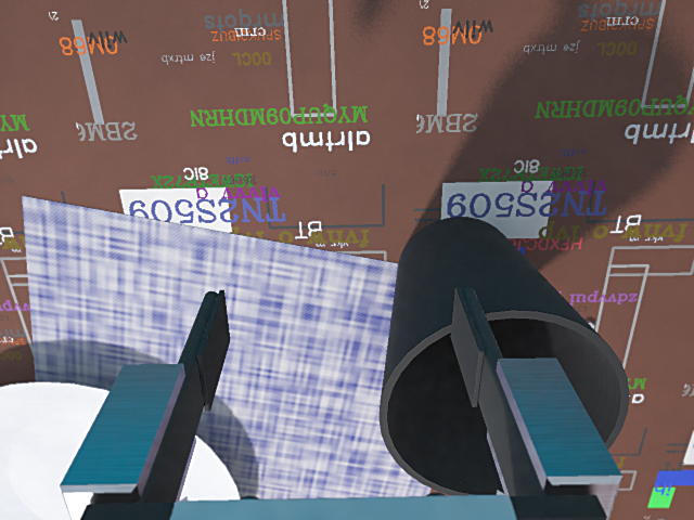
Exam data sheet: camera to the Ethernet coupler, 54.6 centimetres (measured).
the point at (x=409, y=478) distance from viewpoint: 38.2 centimetres.
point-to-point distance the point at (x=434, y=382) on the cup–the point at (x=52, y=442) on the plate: 25.7 centimetres.
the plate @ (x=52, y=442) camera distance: 36.8 centimetres.
